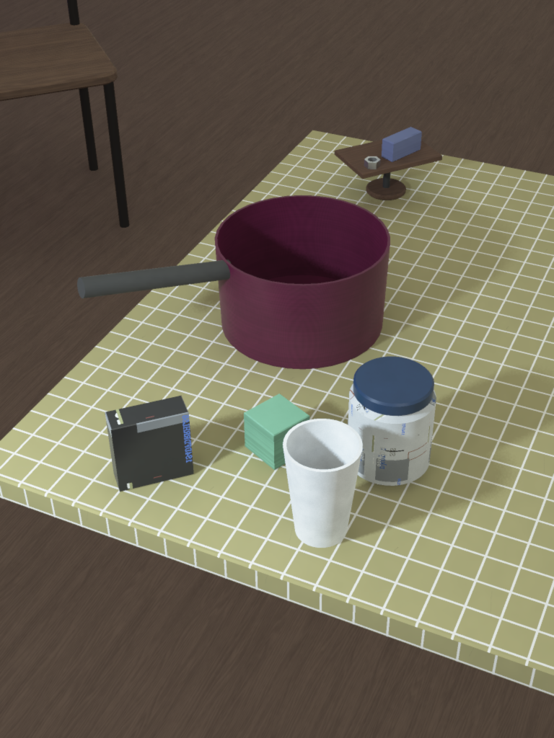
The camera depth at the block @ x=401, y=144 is 57.2 in.
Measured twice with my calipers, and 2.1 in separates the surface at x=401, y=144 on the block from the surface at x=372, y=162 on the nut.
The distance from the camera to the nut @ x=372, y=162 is 57.8 in.
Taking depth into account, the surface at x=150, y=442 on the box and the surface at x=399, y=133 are 26.9 in apart.
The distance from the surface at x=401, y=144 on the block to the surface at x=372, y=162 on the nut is 2.1 in.
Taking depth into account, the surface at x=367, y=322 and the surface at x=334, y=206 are 6.8 in apart.
